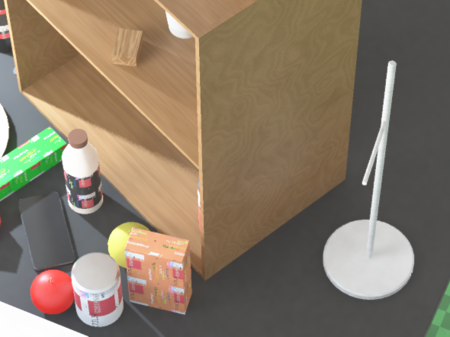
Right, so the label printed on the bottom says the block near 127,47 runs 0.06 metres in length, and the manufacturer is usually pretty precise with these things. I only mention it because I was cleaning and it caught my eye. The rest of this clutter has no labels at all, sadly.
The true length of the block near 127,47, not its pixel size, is 0.06 metres.
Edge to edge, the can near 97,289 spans 0.08 metres.
